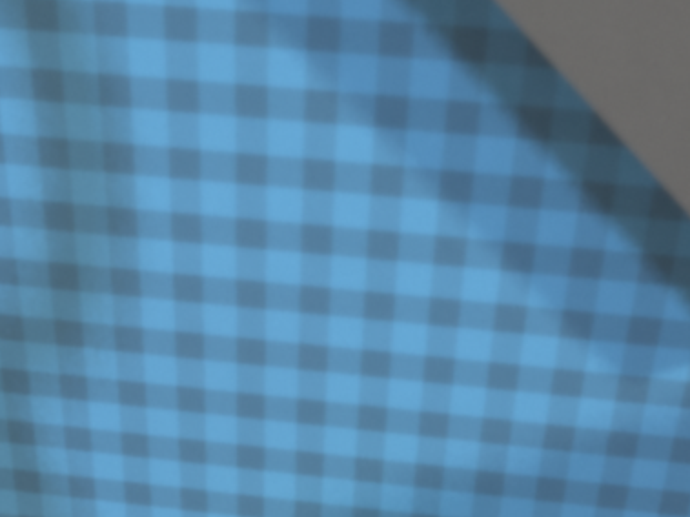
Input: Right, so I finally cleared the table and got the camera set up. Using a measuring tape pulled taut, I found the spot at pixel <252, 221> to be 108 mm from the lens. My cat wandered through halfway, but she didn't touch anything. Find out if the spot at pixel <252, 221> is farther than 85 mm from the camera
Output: Yes.
